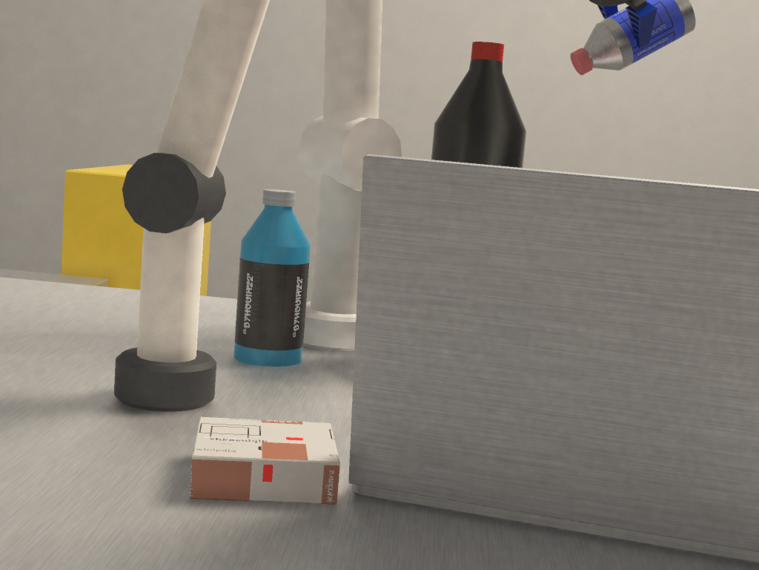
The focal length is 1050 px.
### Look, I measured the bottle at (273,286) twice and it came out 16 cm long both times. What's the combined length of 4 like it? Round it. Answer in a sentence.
Going by the figure you gave, it's 64 cm.

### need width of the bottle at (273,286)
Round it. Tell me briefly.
6 cm

